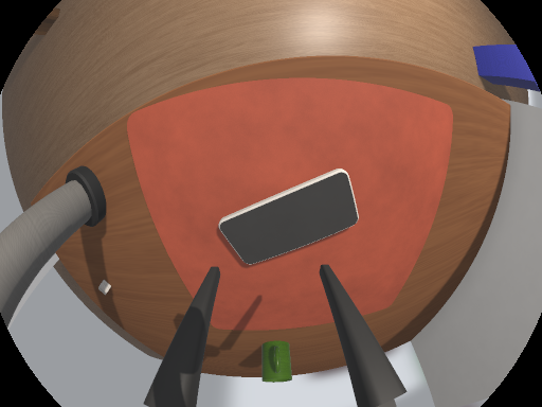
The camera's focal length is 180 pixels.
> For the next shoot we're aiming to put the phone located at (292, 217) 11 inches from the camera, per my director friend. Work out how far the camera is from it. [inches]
7.2
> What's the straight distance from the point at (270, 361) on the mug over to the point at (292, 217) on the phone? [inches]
14.2
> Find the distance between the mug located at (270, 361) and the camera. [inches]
11.8
